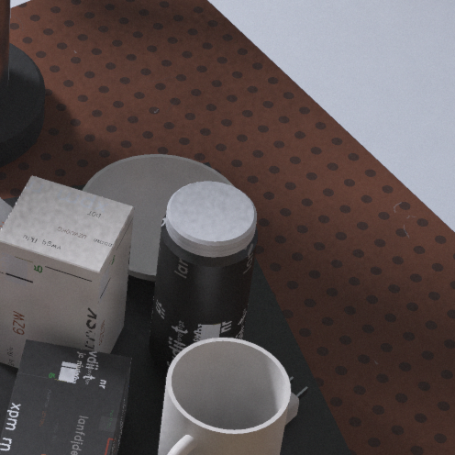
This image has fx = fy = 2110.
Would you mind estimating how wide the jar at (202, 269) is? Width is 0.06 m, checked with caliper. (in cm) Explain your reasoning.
Real size ≈ 6.0 cm (from the question)
There's nothing to calculate: the width is 6.0 cm.
